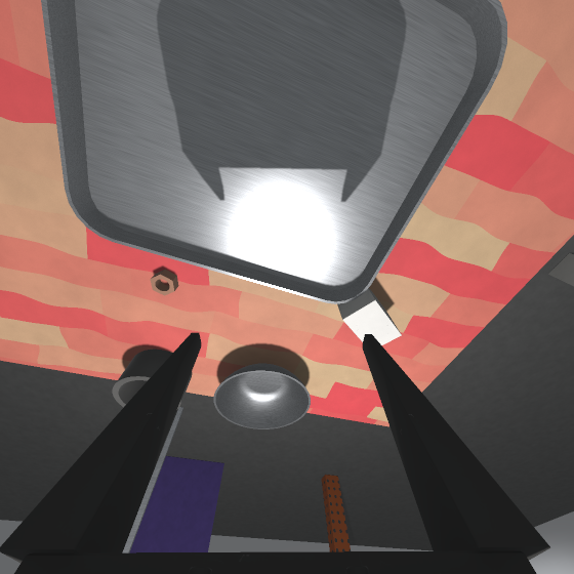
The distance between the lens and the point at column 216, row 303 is 31 cm.
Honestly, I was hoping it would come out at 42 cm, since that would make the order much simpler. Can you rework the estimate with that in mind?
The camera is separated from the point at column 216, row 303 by 31 cm.
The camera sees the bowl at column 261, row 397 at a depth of 40 cm.
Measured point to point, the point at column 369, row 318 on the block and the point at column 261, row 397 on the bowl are 25 cm apart.
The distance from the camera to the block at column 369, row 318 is 26 cm.
